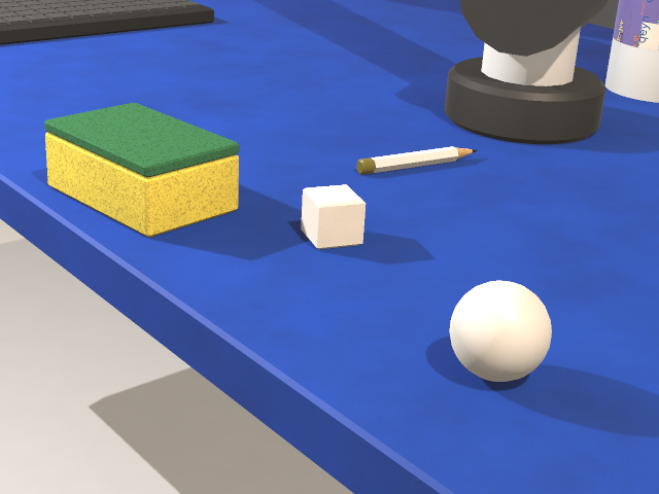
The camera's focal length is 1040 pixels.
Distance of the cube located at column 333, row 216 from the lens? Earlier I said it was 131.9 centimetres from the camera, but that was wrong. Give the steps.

Real span ≈ 3.3 cm
Edges: (302, 216), (363, 216)
Apparent span = 363 − 302 = 61 px
Distance from the camera = focal length × real span ÷ apparent span = 1040 × 3.3 ÷ 61 = 56.3 cm
